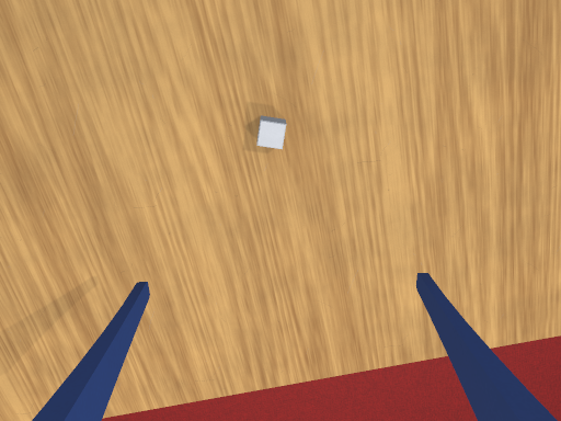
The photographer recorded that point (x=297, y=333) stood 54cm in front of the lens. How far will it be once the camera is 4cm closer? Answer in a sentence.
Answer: It works out to 50cm.
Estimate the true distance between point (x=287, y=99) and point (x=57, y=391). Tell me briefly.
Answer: Straight line: 37cm.
